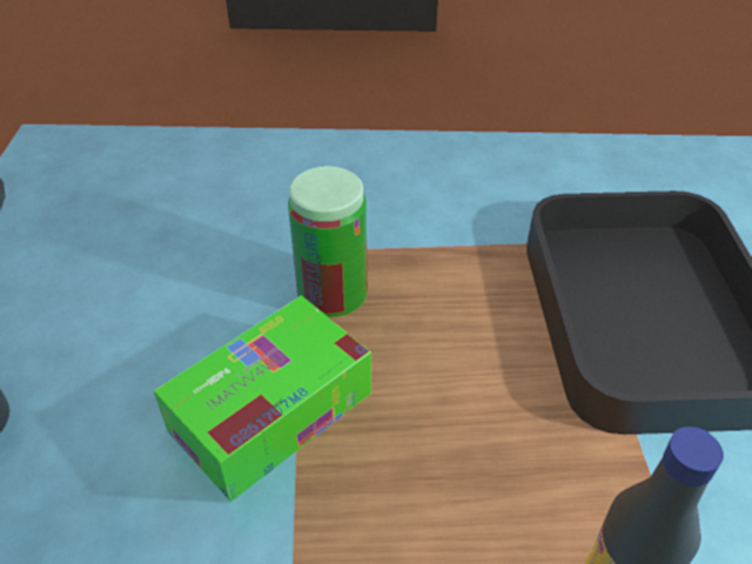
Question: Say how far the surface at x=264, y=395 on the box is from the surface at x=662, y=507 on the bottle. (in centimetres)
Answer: 34.6

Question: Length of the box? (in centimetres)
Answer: 18.3

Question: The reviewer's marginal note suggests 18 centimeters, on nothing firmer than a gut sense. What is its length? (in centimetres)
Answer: 18.3

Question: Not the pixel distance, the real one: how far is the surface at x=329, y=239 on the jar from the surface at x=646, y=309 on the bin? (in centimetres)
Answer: 36.7

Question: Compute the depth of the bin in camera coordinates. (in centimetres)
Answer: 82.4

